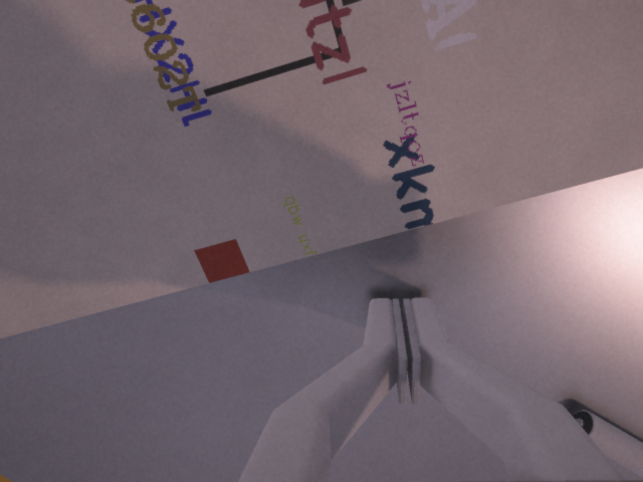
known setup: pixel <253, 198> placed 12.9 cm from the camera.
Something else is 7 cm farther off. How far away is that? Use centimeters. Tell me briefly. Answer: That would be 19.9 cm.
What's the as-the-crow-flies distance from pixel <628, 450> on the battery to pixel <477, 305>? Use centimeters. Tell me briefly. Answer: It comes to 7.3 cm.
